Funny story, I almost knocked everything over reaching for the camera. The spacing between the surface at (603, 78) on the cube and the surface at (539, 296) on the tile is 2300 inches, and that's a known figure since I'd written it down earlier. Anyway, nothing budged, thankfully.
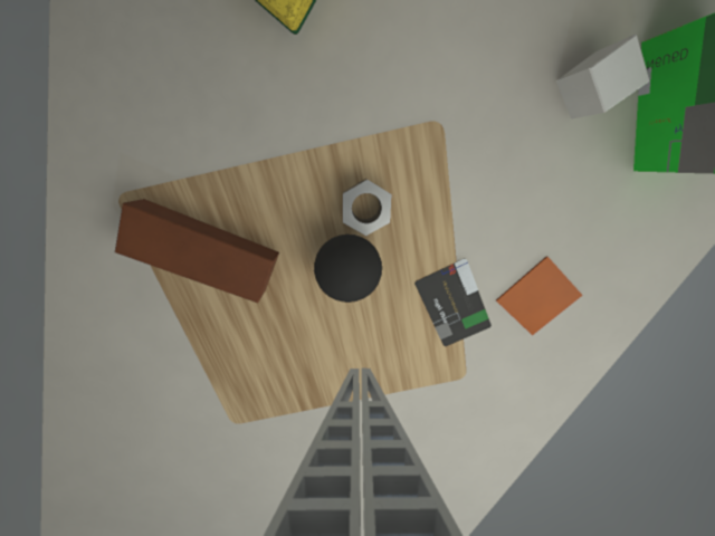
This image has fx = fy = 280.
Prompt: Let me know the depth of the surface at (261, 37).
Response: 7.8 inches.

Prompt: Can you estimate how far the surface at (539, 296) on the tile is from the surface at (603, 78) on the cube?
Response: Roughly 7.2 inches. The 2300 inches figure must have the wrong number or unit.

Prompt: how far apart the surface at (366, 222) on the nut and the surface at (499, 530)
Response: 101.2 inches.

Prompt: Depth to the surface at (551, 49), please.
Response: 8.2 inches.

